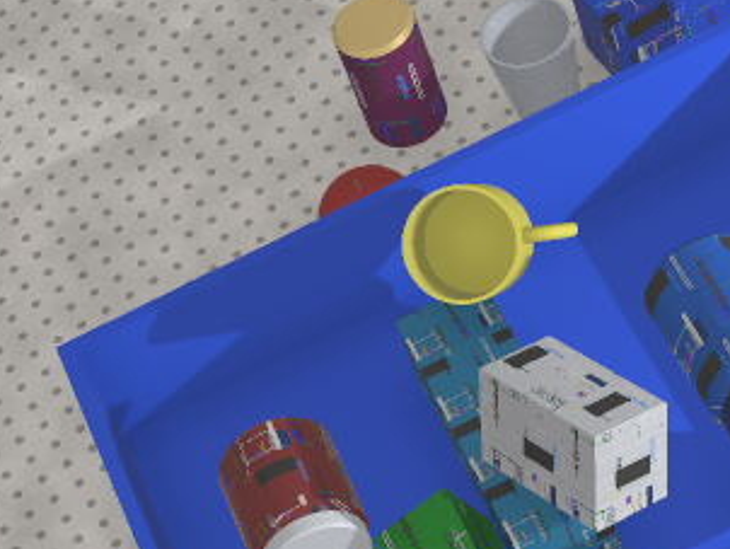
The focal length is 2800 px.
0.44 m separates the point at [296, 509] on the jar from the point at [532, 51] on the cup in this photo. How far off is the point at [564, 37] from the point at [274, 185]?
In the real scene, the point at [274, 185] and the point at [564, 37] are separated by 0.23 m, point to point.
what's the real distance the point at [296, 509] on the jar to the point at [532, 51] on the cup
The segment joining the point at [296, 509] on the jar and the point at [532, 51] on the cup has a length of 0.44 m.
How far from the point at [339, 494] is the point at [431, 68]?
Measured in 3D, the distance from the point at [431, 68] to the point at [339, 494] is 0.38 m.
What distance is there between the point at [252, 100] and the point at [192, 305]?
Taking depth into account, the point at [252, 100] and the point at [192, 305] are 0.27 m apart.
